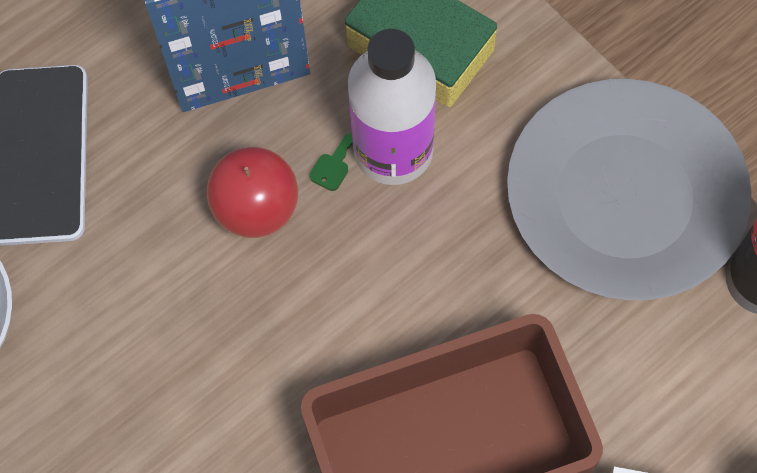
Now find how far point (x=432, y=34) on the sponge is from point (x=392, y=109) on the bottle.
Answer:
12.4 cm.
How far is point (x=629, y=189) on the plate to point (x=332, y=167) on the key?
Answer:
21.5 cm.
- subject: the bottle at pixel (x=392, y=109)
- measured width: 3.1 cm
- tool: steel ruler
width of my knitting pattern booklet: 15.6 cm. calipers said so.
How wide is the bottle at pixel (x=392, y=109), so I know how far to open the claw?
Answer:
3.1 cm.
